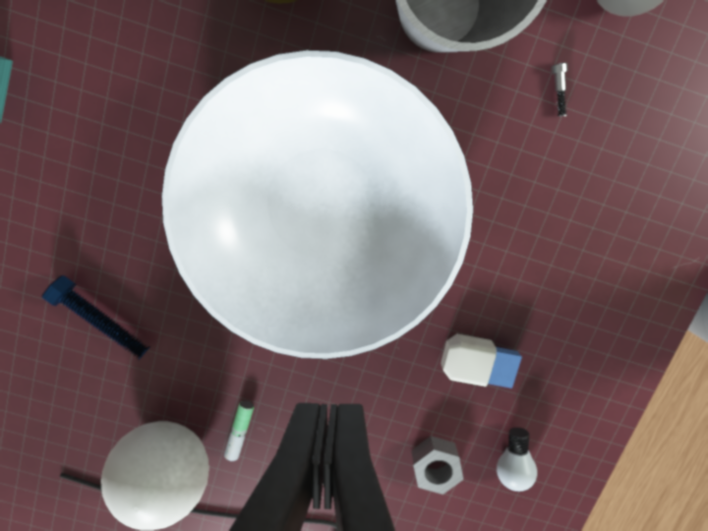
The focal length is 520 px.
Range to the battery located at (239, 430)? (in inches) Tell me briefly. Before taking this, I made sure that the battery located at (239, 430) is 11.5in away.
The depth is 11.5in.
